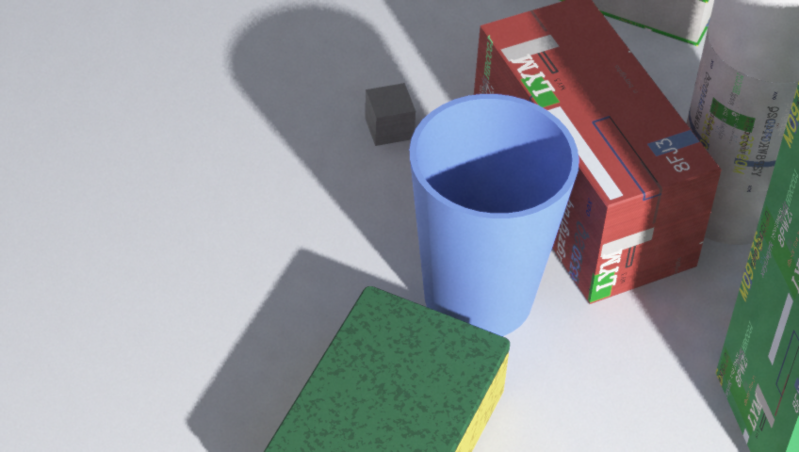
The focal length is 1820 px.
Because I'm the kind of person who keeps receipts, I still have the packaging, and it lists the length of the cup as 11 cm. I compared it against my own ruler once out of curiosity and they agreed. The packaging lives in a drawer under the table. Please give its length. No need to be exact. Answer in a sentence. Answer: The true length of the cup, not its pixel size, is 11 cm.
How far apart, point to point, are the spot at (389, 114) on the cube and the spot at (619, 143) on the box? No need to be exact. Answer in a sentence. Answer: In the real scene, the spot at (389, 114) on the cube and the spot at (619, 143) on the box are separated by 14 cm, point to point.
